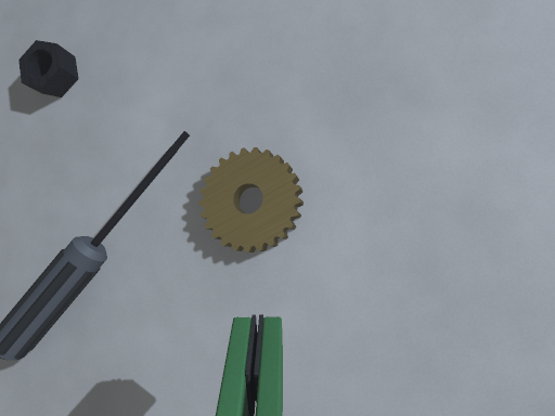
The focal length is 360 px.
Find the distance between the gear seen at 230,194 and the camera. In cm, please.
Approx. 16.9 cm
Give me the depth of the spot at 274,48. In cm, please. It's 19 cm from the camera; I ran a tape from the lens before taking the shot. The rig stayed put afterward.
19 cm
